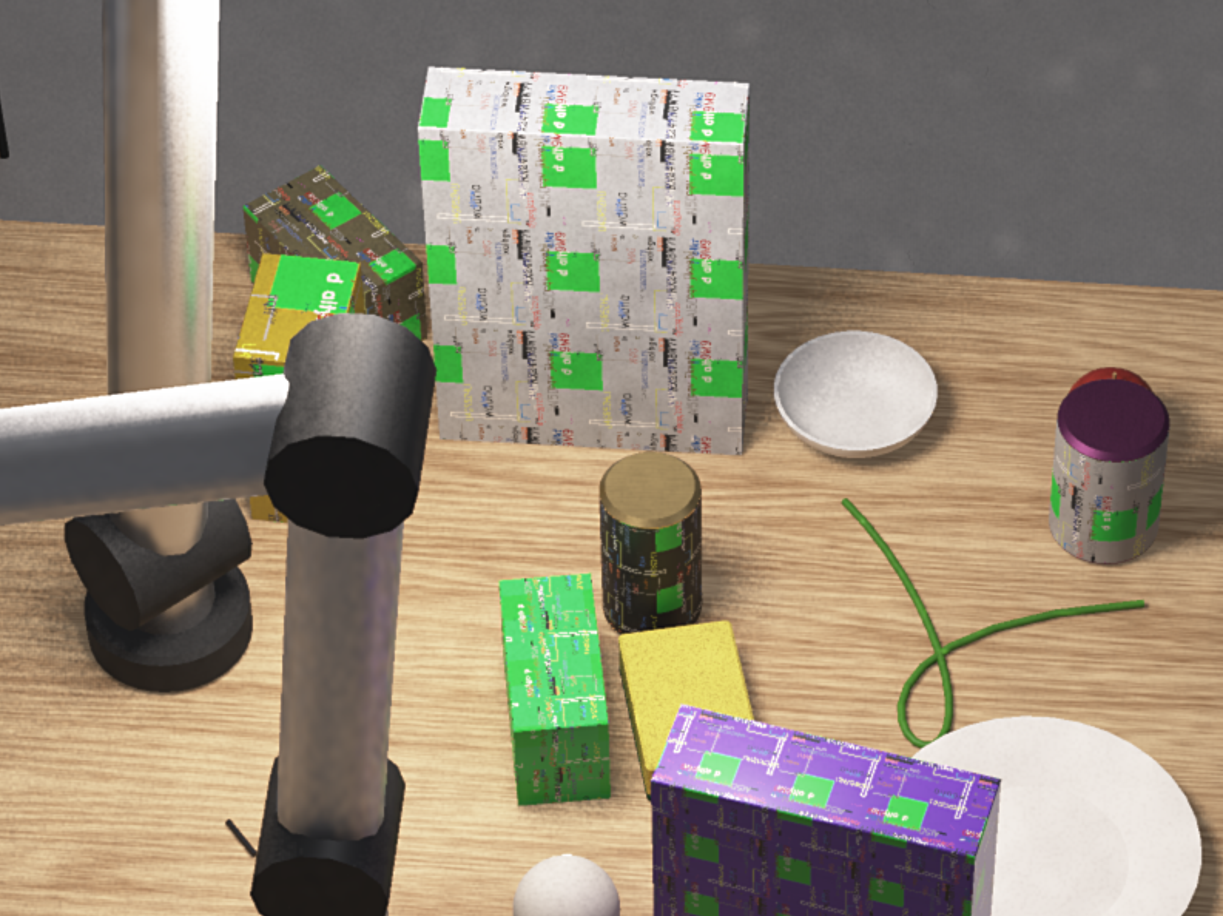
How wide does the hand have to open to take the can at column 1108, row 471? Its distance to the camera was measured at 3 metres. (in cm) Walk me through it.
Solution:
Distance from the camera ≈ 300.0 cm, as given
Edge pixels: (1054, 467), (1163, 476)
Span in the image = √((1163 − 1054)² + (476 − 467)²) = 109 px
Focal length ≈ 4520 px
Actual span = distance from the camera × span in the image / focal length = 300.0 × 109 / 4520 = 7.2 cm
